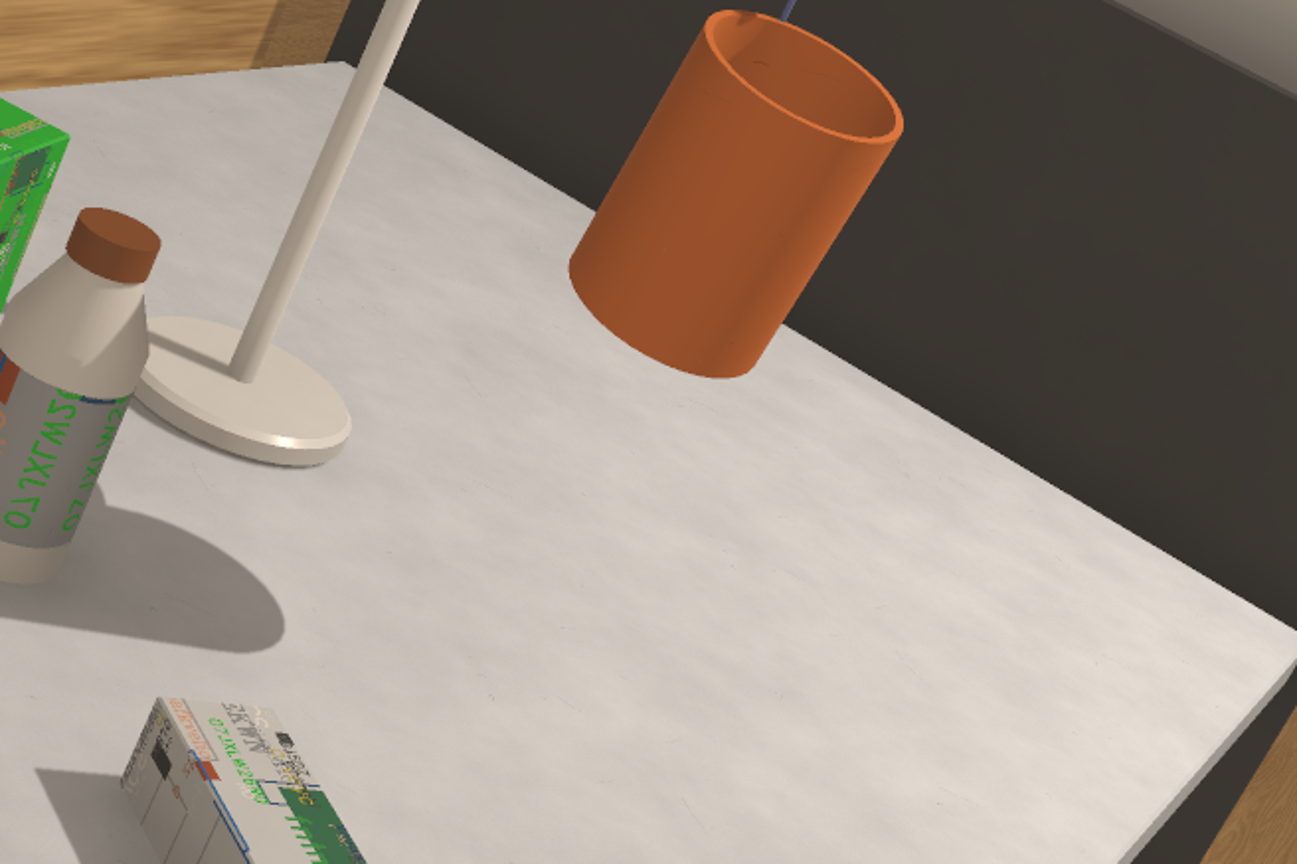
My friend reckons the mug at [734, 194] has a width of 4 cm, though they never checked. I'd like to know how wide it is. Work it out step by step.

Distance ≈ 94.1 cm
Edge pixels: (639, 140), (825, 252)
Apparent size = √((825 - 639)² + (252 - 140)²) = 217 px
Focal length ≈ 2770 px
Real size = distance · apparent size / focal length = 94.1 · 217 / 2770 = 7.4 cm
